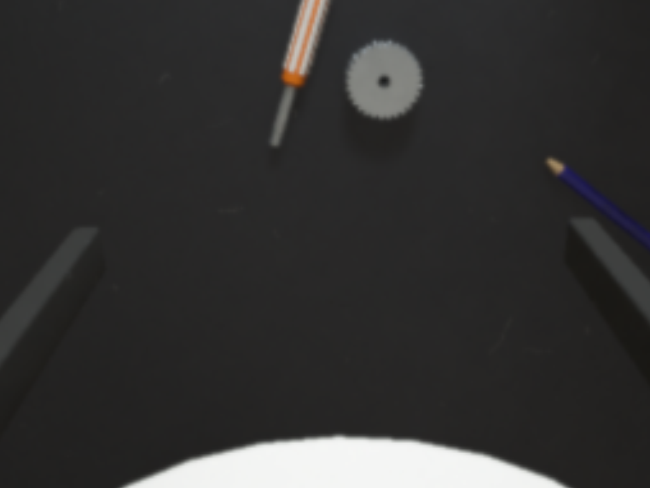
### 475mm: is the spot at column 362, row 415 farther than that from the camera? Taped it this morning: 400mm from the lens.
no

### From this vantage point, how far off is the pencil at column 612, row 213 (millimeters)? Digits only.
344

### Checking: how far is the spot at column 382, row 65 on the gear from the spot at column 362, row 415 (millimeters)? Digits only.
198

